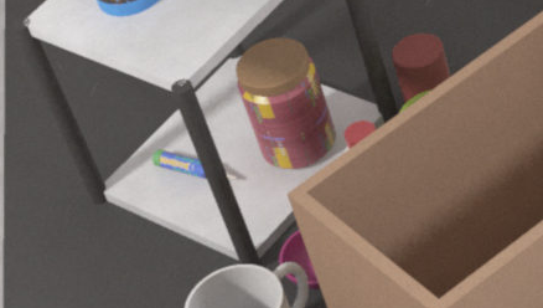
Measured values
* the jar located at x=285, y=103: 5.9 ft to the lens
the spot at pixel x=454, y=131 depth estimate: 5.3 ft
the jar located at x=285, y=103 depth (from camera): 5.9 ft
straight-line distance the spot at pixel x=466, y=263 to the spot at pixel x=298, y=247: 0.6 ft
